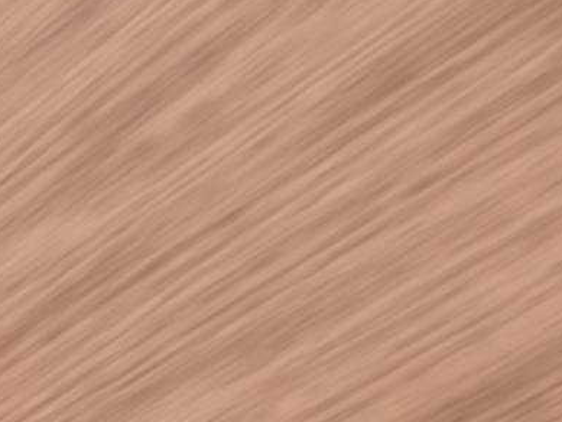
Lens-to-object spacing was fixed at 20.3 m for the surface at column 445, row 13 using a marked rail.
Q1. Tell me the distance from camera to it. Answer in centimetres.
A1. Roughly 20.3 centimetres. The 20.3 m figure must have the wrong number or unit.

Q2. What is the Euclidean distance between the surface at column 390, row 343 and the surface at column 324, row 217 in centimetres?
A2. 4.6 centimetres.

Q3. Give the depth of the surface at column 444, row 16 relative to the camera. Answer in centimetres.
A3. 20.3 centimetres.

